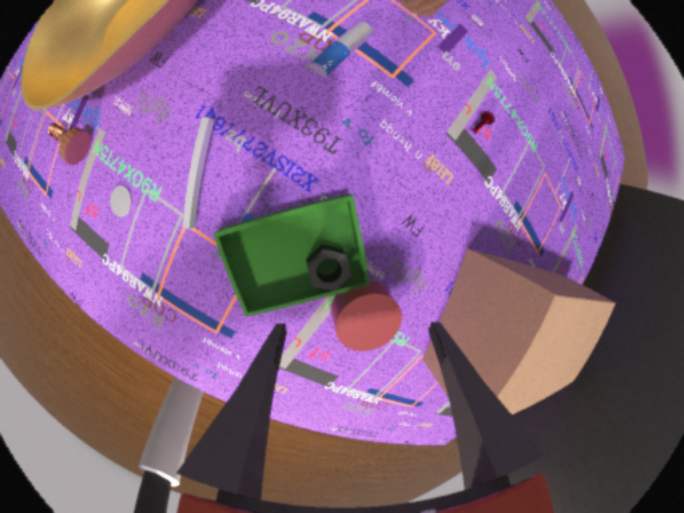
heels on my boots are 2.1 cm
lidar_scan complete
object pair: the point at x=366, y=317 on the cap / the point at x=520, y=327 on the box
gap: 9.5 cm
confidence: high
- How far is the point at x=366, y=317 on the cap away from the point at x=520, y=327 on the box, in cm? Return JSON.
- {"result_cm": 9.5}
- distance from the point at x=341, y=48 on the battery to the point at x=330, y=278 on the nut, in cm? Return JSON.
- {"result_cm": 13.9}
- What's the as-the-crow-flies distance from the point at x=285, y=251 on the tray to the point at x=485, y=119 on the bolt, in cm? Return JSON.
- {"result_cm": 16.8}
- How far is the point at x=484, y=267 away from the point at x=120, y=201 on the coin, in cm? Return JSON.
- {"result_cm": 25.5}
